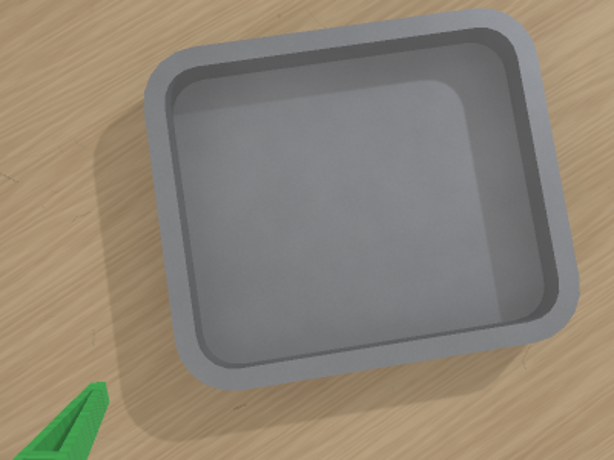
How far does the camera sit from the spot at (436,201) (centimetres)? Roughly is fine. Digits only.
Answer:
24
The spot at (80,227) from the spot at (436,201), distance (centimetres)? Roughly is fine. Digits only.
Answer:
14
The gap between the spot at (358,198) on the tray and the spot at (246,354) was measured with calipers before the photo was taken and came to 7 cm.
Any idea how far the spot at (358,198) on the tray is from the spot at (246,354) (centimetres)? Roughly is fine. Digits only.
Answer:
7
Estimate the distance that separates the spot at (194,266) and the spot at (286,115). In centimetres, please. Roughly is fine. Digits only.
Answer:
7
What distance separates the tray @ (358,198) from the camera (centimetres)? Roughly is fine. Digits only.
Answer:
23
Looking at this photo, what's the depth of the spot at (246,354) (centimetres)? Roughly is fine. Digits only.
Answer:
23
